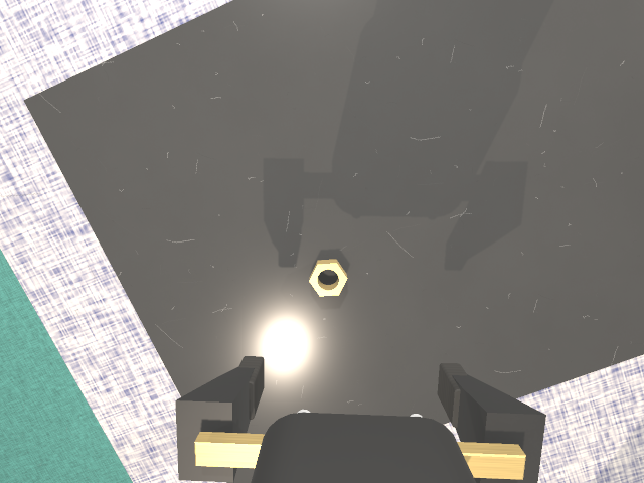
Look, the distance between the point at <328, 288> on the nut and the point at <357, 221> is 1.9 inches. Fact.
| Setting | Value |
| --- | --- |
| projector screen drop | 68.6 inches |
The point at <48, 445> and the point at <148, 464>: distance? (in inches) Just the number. 58.8
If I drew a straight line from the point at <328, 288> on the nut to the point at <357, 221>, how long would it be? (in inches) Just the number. 1.9
